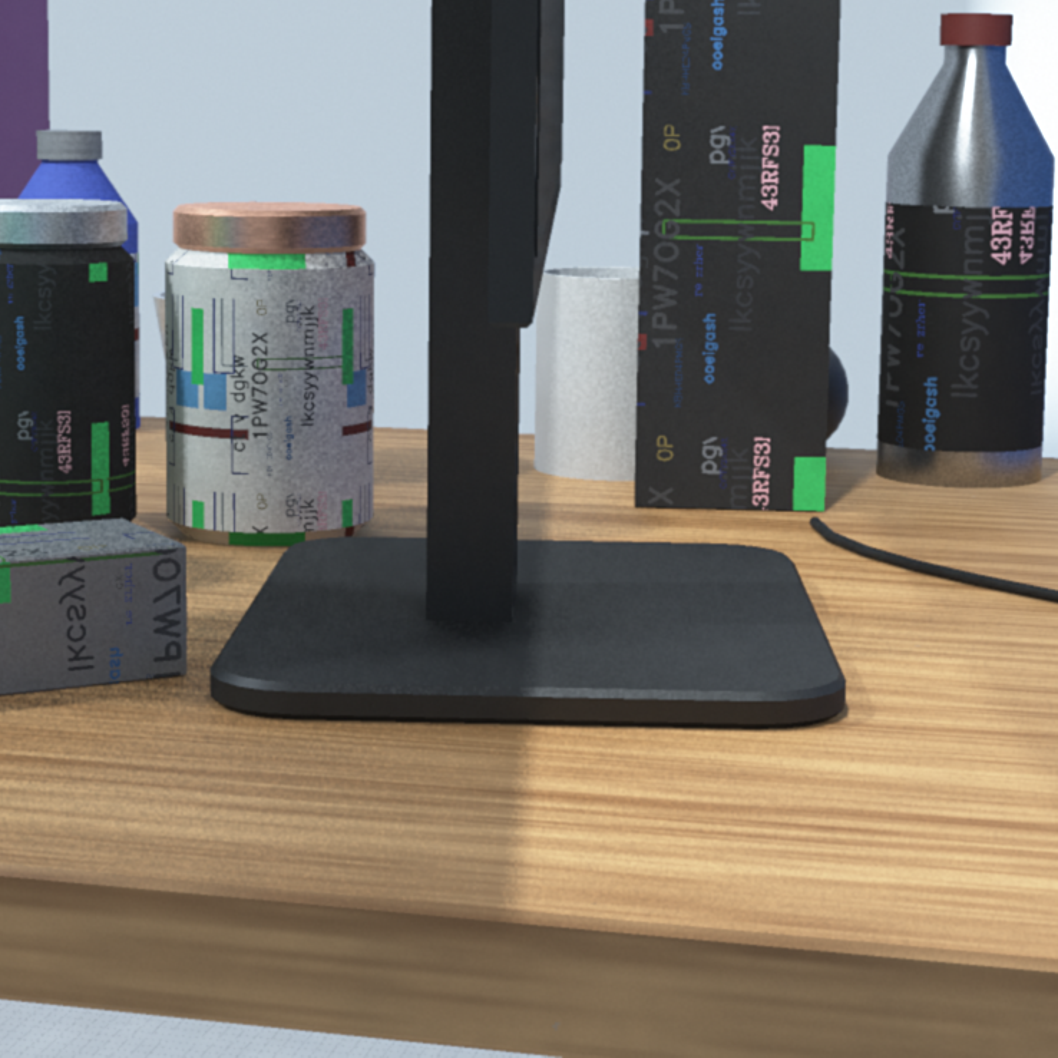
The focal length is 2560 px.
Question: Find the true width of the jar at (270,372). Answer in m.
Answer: 0.074m.

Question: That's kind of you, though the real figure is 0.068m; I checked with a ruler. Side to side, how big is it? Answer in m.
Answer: 0.068m.

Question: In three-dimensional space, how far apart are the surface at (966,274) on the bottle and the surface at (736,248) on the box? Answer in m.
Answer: 0.111m.

